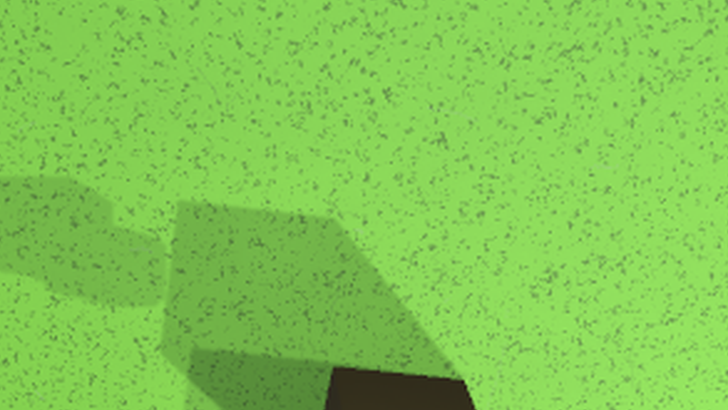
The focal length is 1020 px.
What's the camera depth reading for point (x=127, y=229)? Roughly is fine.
It's 23 centimetres away.

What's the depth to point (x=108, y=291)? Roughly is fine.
Looks like 24 centimetres.

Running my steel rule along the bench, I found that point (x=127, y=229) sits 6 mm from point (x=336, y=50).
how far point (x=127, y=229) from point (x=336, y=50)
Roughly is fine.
About 6 centimetres, going by the photo. Is 6 mm a typo?

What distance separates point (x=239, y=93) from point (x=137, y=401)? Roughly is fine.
About 9 centimetres, straight-line.

